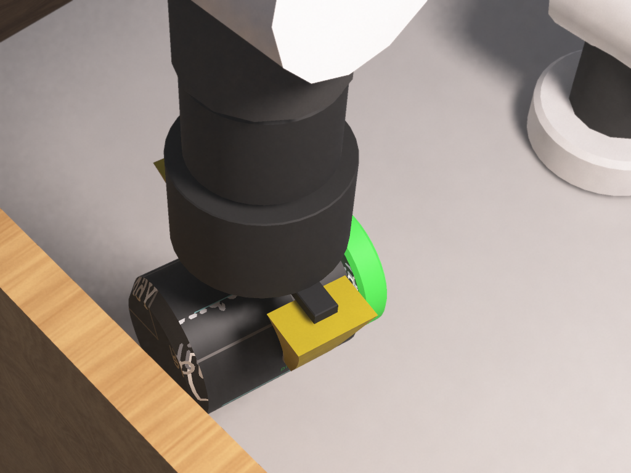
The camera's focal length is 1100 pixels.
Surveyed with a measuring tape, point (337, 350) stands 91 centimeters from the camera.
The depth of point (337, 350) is 91 centimeters.
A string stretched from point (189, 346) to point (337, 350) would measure 29.6 centimeters.
